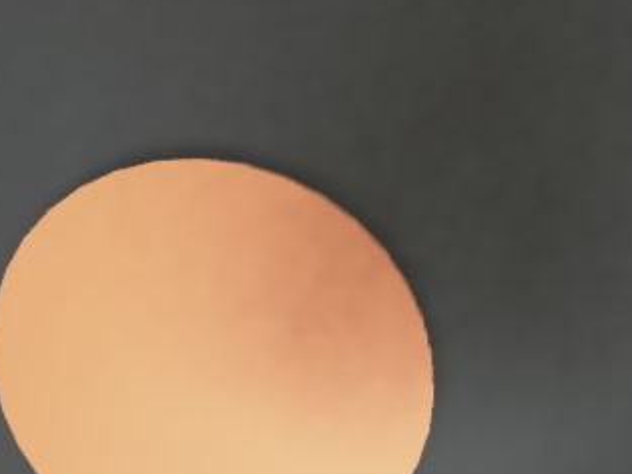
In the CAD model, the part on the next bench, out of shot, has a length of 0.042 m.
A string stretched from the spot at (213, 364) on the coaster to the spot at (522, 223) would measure 0.076 m.
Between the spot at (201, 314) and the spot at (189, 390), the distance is 0.019 m.
